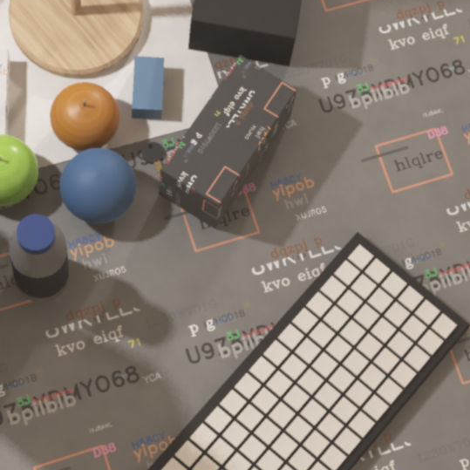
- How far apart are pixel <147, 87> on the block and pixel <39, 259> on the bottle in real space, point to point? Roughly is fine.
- Approx. 0.2 m.
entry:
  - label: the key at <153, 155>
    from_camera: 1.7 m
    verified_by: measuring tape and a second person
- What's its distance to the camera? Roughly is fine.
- 1.7 m.
